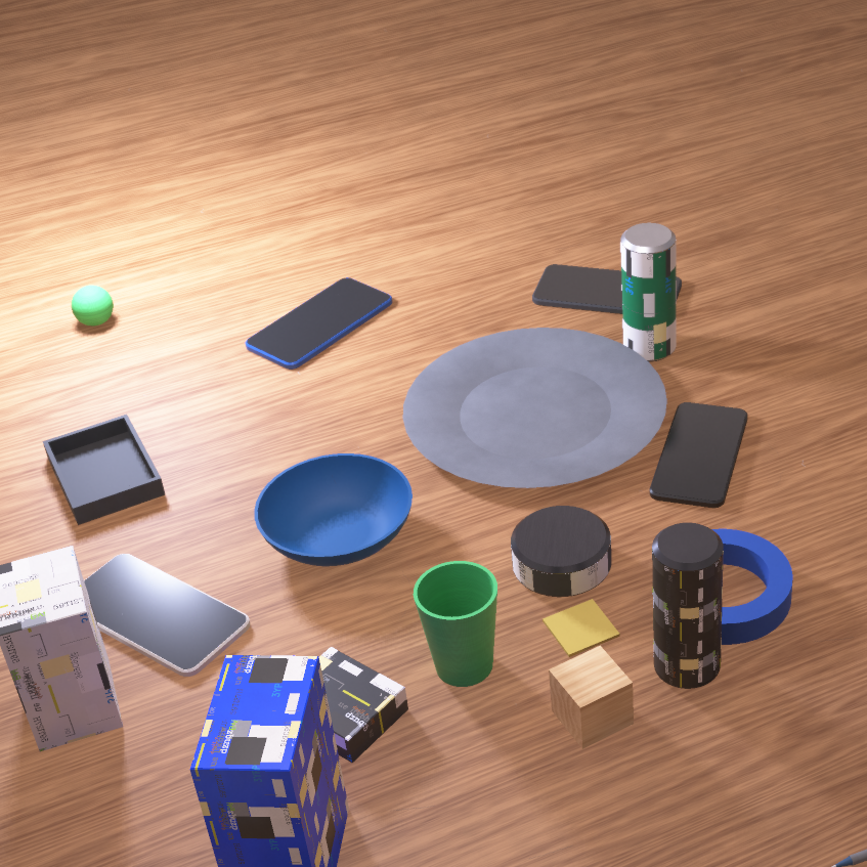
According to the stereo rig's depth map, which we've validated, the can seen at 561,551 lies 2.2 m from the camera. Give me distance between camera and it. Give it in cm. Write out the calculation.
Depth ≈ 220.0 cm (from the question)
No estimate is needed, so the answer is 220.0 cm.
